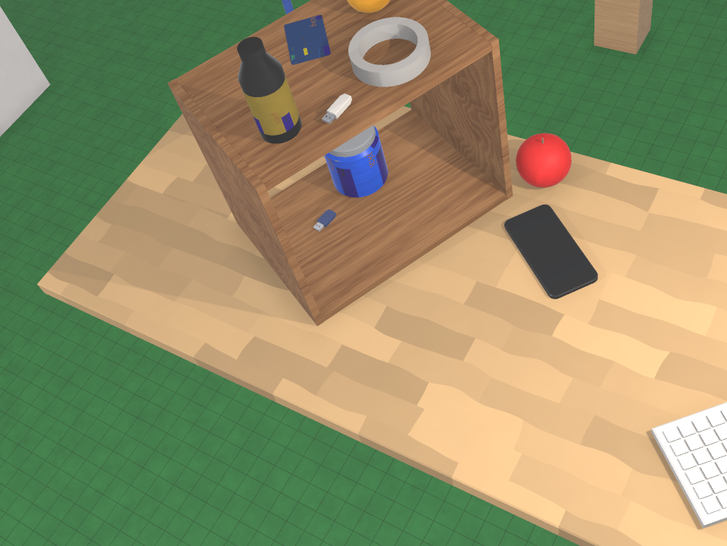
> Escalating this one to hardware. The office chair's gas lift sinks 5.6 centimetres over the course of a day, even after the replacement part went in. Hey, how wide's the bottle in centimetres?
5.2 centimetres
